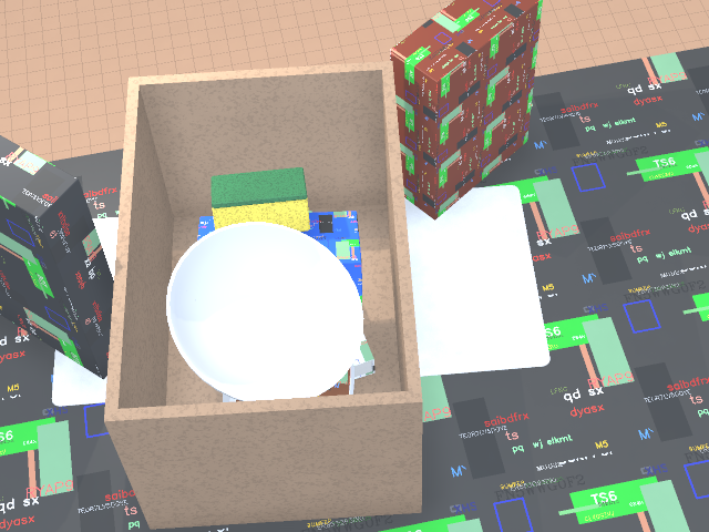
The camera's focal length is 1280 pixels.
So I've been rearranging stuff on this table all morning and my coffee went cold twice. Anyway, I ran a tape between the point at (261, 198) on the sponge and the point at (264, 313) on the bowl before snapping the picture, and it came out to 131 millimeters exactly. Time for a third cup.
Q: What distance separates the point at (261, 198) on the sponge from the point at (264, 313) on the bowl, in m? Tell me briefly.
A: Straight line: 0.131 m.
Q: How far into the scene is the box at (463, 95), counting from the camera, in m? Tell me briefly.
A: That's 1.519 m.
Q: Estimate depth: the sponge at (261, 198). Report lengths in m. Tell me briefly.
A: It's 1.412 m away.
